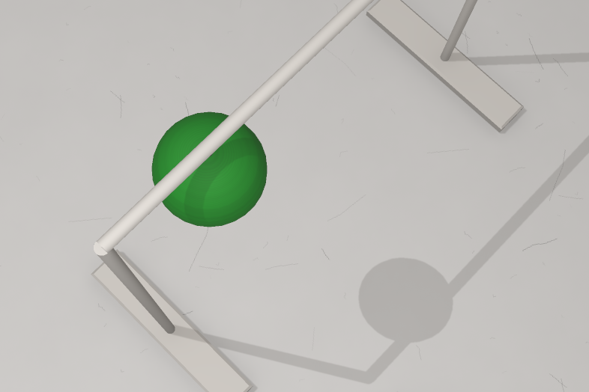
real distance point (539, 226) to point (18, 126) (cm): 46.1
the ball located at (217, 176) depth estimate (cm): 46.8
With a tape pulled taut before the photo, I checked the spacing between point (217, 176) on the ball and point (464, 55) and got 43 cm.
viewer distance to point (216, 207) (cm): 47.4
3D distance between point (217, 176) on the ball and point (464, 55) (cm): 43
